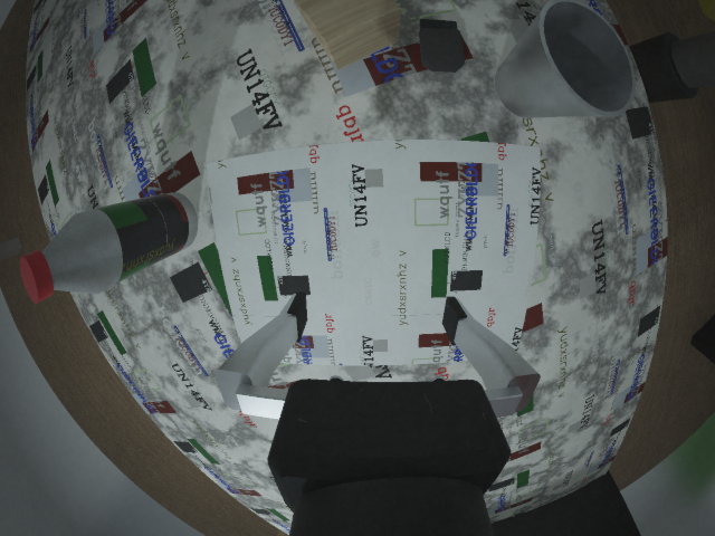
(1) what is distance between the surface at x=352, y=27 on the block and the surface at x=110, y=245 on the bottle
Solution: 209 millimeters
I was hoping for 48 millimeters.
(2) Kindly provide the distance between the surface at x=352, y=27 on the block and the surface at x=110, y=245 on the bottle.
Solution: 209 millimeters
